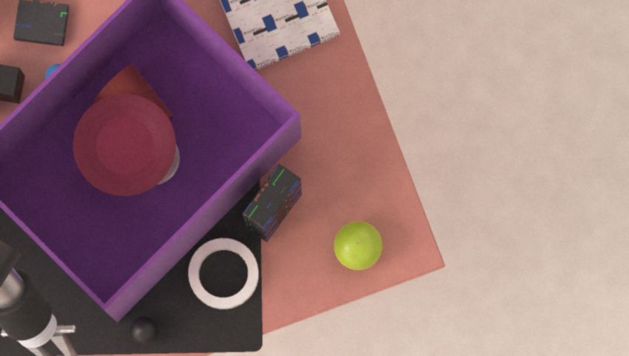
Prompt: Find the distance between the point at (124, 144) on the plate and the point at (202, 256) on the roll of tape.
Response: A string stretched from the point at (124, 144) on the plate to the point at (202, 256) on the roll of tape would measure 0.21 m.

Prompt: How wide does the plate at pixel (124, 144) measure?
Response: The physical width of the plate at pixel (124, 144) comes out to 0.15 m.

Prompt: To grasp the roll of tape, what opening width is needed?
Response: The physical width of the roll of tape comes out to 0.1 m.

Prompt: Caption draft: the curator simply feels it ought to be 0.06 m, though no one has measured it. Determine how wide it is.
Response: The span of the roll of tape from edge to edge is 0.1 m.

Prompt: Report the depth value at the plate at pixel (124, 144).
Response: The depth at the plate at pixel (124, 144) is 3.56 m.

